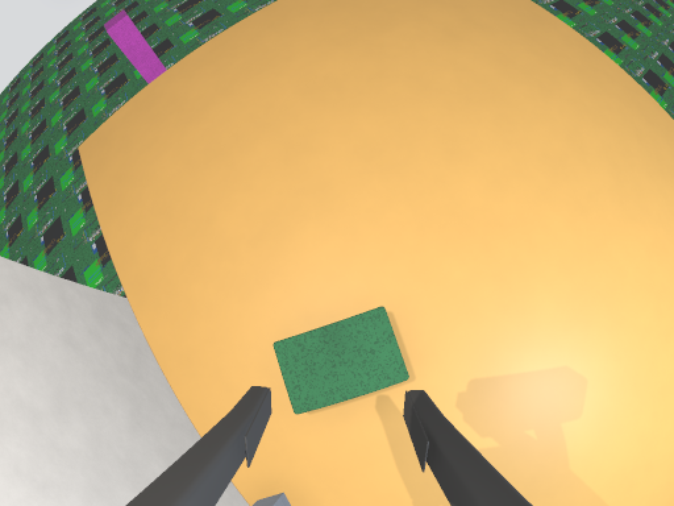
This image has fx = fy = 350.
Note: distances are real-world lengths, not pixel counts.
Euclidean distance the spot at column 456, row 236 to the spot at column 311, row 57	33.6 cm
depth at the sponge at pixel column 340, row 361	29.9 cm
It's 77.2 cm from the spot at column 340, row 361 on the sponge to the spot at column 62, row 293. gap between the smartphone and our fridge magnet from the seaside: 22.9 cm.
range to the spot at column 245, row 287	37.1 cm
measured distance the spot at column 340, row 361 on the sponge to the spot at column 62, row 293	77.2 cm
